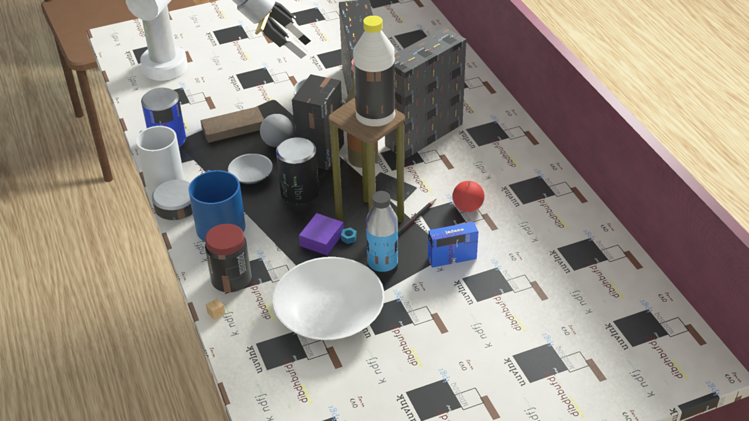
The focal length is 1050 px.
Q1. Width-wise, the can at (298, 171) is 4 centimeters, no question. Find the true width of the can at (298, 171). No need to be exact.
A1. 4 centimeters.

